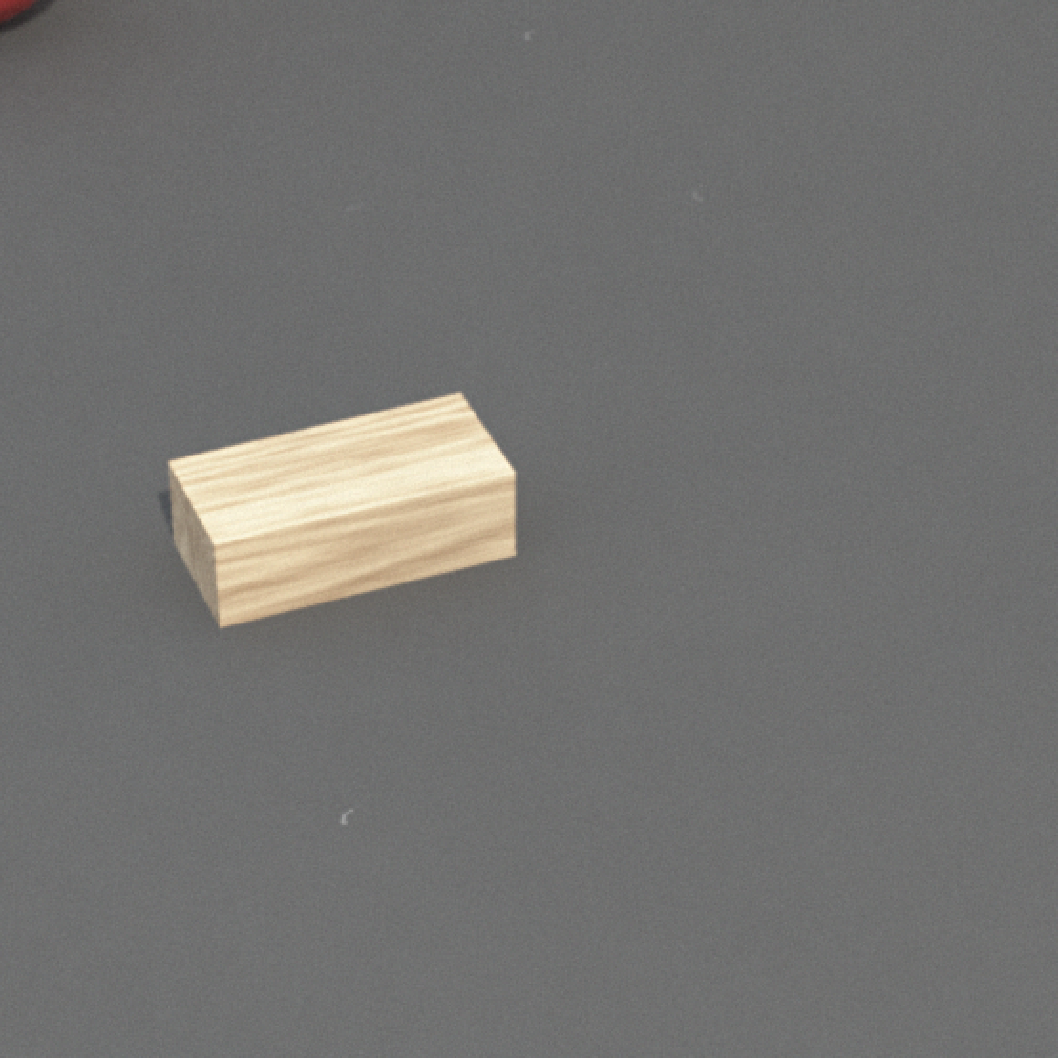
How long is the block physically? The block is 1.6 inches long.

1.6 inches

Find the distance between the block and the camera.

~16.8 inches

